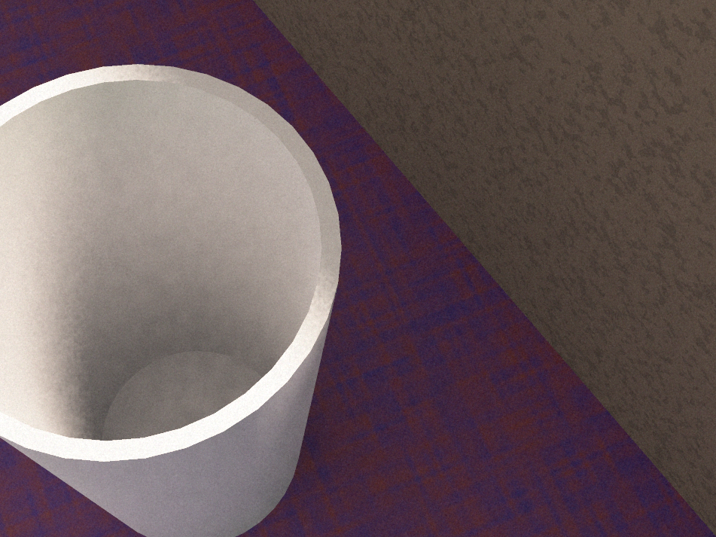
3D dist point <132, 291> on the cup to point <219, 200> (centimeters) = 4
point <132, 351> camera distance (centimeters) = 28
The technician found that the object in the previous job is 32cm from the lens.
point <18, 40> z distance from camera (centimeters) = 33
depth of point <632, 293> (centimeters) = 24
